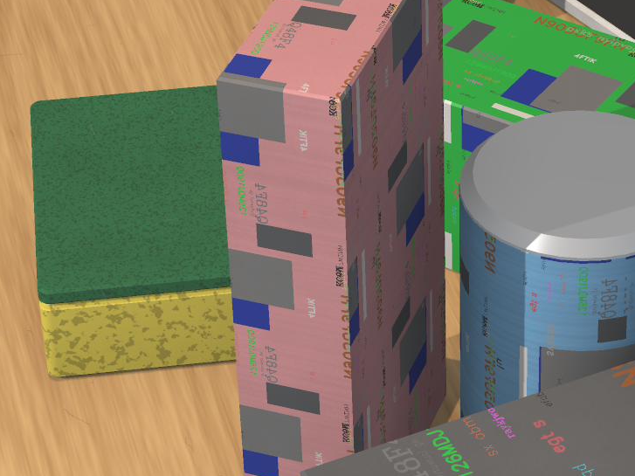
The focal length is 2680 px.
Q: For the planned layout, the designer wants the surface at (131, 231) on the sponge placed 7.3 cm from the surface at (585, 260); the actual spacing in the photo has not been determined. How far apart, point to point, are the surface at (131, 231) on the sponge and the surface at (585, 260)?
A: 19.2 cm.
